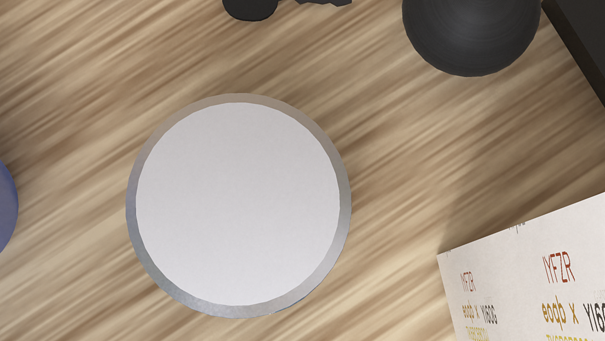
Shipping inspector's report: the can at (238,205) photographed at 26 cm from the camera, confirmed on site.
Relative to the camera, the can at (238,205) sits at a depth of 26 cm.
